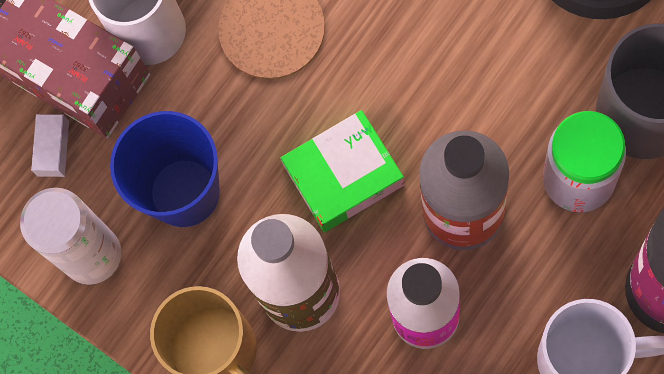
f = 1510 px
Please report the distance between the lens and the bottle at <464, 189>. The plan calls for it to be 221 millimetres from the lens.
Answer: Roughly 1144 millimetres.
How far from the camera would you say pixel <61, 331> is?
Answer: Roughly 2145 millimetres.
